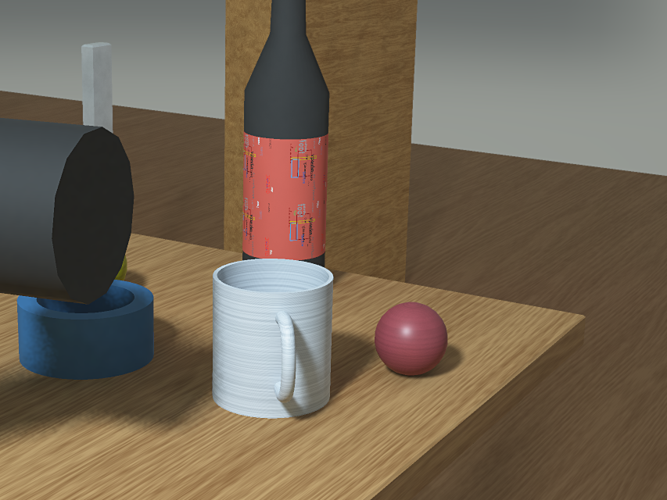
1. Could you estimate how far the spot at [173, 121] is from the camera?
Around 6181 millimeters.
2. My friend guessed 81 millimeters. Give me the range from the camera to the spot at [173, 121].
Around 6181 millimeters.
